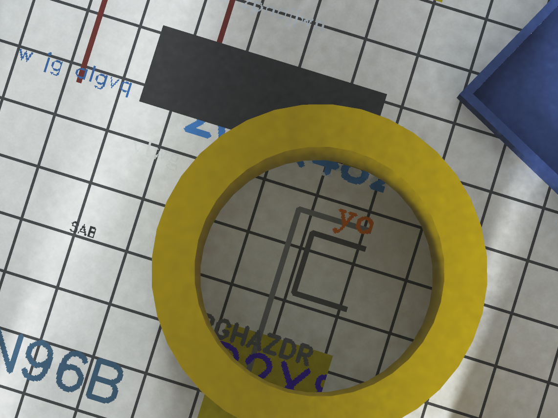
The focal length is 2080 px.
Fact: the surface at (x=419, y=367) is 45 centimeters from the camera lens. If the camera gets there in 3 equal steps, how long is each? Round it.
It works out to 15 centimeters.
